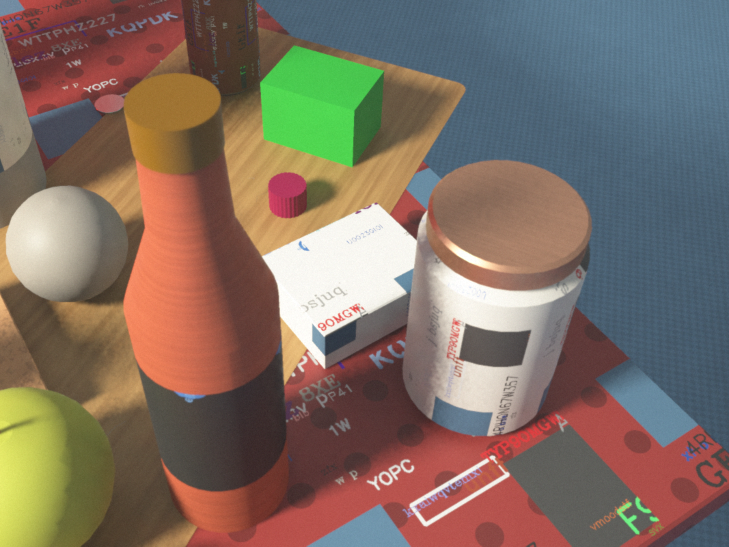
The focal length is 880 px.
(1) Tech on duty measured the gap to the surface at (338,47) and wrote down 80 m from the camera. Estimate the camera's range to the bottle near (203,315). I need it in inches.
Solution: Approx. 12.4 in
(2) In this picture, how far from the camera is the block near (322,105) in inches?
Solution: Approx. 22.9 in
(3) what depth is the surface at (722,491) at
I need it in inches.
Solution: Approx. 17.8 in
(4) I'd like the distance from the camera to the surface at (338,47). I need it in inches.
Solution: I think there's been a mix-up: it looks like 80 in, not 80 m.
